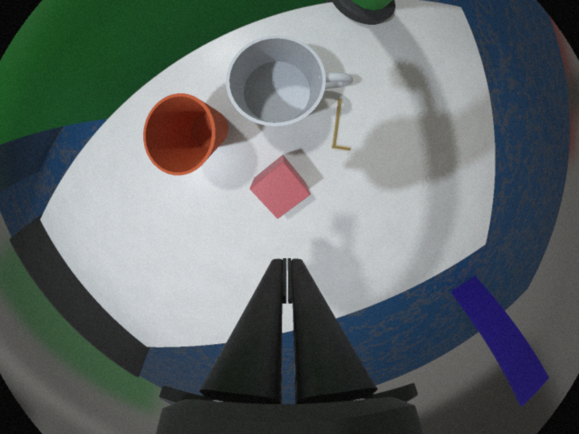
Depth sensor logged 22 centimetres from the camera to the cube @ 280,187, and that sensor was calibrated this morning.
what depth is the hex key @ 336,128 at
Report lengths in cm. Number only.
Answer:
23.4
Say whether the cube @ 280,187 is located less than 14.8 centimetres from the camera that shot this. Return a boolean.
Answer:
false
